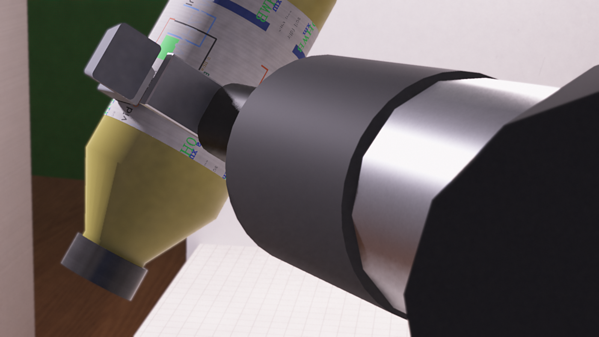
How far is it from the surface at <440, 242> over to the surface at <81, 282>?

~2879 mm

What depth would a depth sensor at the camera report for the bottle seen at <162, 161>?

I'd estimate 409 mm.

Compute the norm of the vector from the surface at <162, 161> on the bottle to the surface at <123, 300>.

Just about 2516 mm.

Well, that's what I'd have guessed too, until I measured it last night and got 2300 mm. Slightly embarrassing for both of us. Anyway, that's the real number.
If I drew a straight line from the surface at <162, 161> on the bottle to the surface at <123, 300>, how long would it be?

According to the information above, 2300 mm.

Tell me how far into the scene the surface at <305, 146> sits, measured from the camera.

The camera is 264 mm from the surface at <305, 146>.

